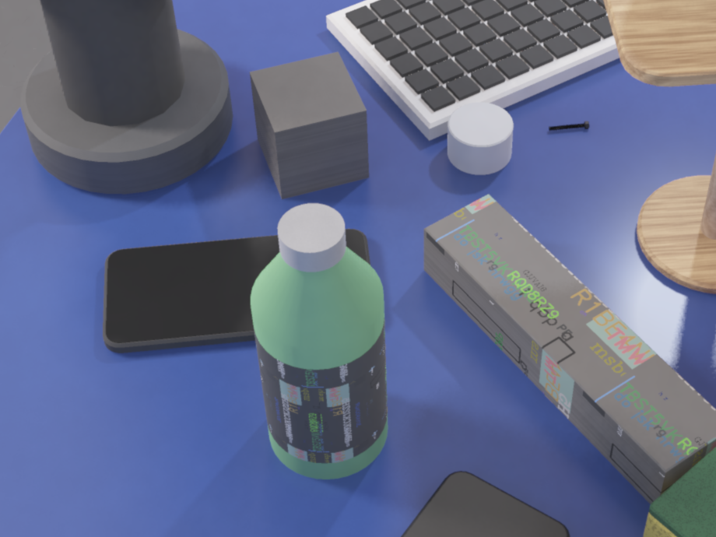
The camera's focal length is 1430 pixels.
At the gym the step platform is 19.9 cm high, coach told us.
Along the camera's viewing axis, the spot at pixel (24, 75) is 236.1 cm out.
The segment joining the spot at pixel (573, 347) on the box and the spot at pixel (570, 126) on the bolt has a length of 20.6 cm.
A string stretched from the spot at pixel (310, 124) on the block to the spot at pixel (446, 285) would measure 12.3 cm.
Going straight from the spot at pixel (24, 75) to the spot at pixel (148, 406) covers 169.2 cm.
